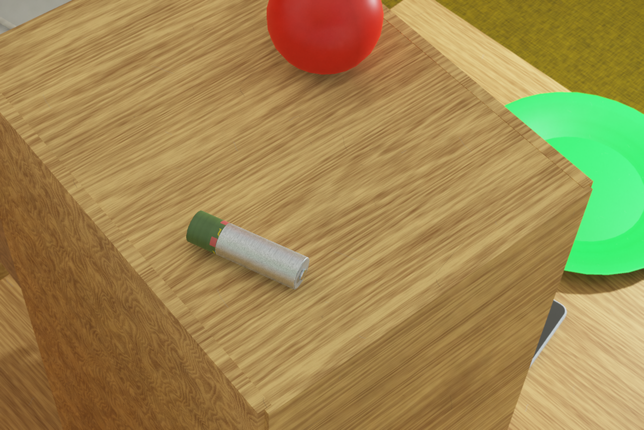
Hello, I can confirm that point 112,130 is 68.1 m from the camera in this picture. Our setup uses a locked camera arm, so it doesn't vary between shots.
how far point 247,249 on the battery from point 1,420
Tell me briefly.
58.3 centimeters or so.
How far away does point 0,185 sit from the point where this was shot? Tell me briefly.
78.5 centimeters, roughly.
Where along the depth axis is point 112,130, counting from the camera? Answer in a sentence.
68.1 m can't be right. It looks like about 68.1 centimeters.
